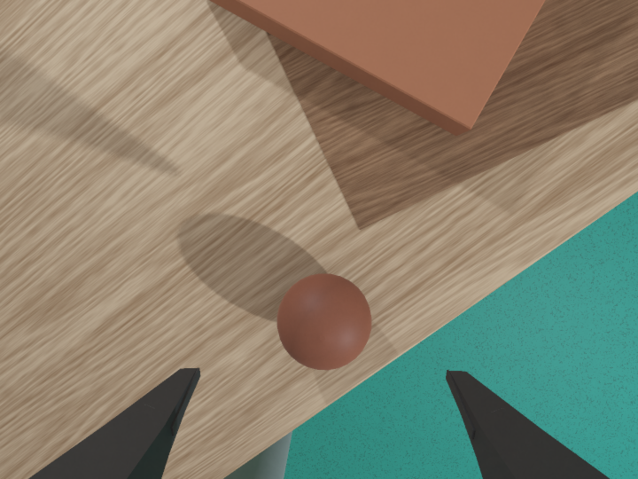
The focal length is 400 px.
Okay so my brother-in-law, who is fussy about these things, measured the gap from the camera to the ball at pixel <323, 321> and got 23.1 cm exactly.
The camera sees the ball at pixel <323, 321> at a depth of 23.1 cm.
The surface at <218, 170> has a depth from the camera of 28.3 cm.
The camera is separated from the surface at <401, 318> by 29 cm.
